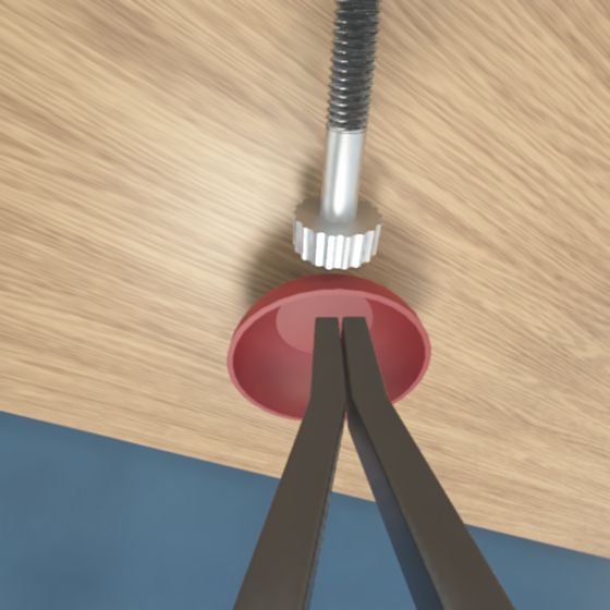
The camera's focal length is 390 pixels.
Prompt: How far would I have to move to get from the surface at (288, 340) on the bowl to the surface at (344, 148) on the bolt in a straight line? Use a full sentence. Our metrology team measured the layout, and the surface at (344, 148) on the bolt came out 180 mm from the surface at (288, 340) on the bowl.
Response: A string stretched from the surface at (288, 340) on the bowl to the surface at (344, 148) on the bolt would measure 180 mm.

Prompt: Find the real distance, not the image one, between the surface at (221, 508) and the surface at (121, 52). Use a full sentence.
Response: The distance from the surface at (221, 508) to the surface at (121, 52) is 755 mm.

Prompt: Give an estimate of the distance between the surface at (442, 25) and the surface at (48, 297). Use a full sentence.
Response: The segment joining the surface at (442, 25) and the surface at (48, 297) has a length of 321 mm.

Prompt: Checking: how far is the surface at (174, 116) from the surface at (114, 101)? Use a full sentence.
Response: The straight-line distance between the surface at (174, 116) and the surface at (114, 101) is 32 mm.

